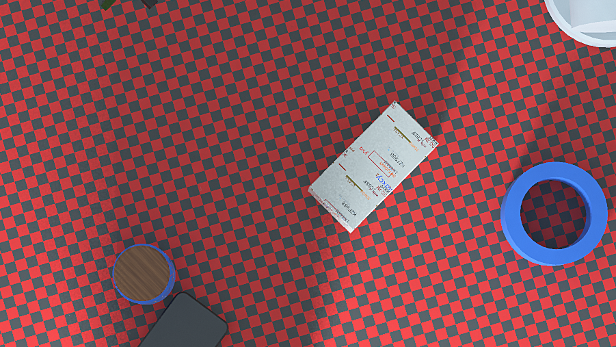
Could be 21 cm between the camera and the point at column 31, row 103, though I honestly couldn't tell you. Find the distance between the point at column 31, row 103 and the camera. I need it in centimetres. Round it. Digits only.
252
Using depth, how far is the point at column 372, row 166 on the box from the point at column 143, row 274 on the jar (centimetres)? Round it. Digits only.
26
